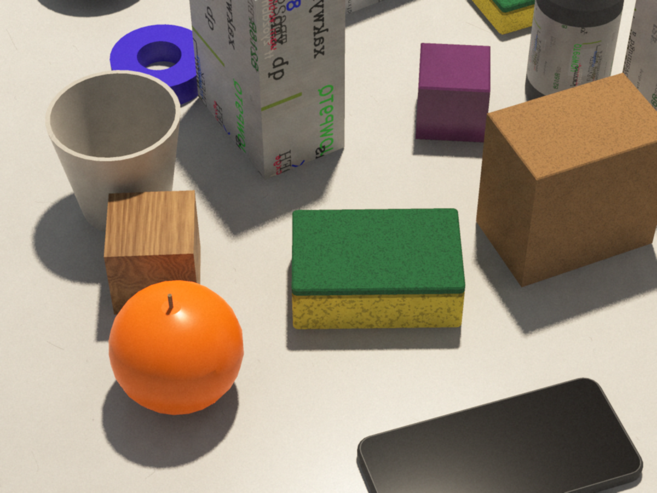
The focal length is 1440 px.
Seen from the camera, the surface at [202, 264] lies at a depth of 92.1 cm.
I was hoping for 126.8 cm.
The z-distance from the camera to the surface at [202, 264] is 92.1 cm.
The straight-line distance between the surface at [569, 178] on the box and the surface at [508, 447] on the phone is 16.1 cm.
